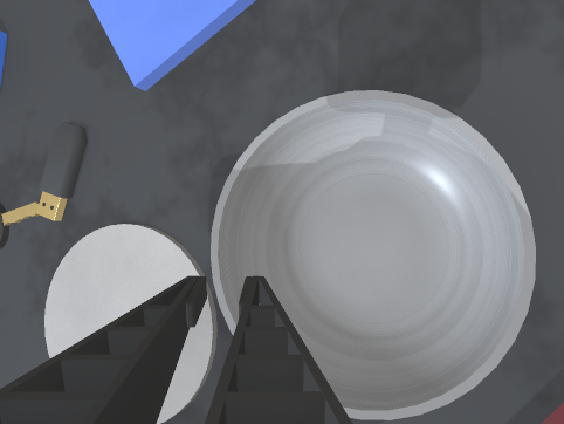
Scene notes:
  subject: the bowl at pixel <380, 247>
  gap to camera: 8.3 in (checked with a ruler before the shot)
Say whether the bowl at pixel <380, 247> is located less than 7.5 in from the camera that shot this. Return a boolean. false
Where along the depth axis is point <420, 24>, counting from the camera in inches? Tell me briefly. 8.3 in from the camera.
